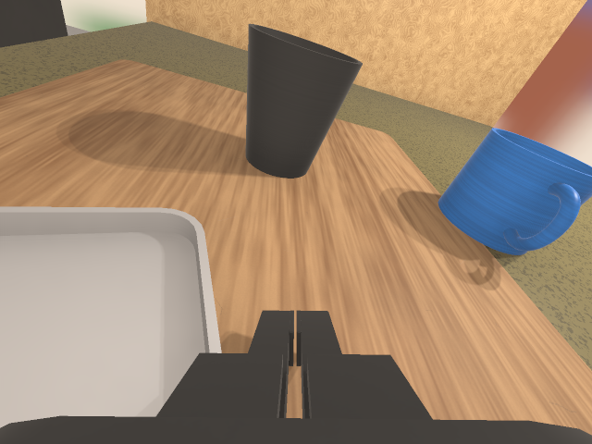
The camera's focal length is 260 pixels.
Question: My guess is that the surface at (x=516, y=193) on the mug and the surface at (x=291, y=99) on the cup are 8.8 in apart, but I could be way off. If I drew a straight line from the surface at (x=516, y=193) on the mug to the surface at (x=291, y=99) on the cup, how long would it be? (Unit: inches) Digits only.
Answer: 7.6

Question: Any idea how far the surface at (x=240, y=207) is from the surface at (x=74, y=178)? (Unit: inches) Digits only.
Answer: 3.9

